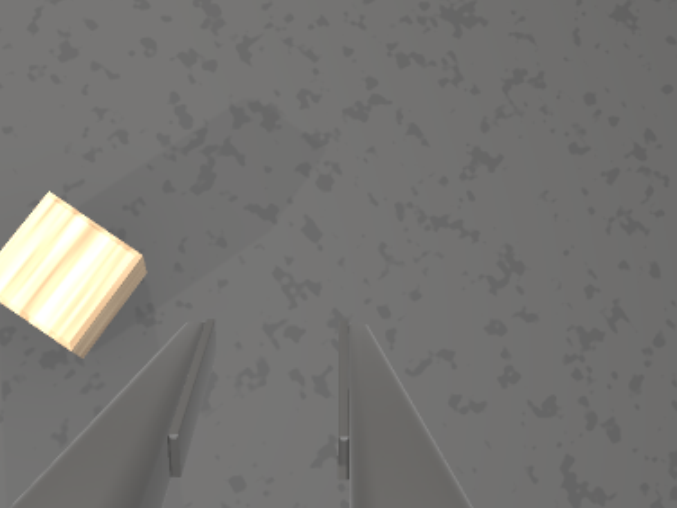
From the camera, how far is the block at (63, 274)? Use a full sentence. The distance from the camera to the block at (63, 274) is 20.5cm.
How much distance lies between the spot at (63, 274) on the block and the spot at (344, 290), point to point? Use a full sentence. In the real scene, the spot at (63, 274) on the block and the spot at (344, 290) are separated by 8cm, point to point.
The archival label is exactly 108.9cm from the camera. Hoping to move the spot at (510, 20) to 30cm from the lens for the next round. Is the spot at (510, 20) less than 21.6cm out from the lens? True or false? false
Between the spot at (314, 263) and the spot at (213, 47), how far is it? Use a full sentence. The straight-line distance between the spot at (213, 47) and the spot at (314, 263) is 7.3cm.
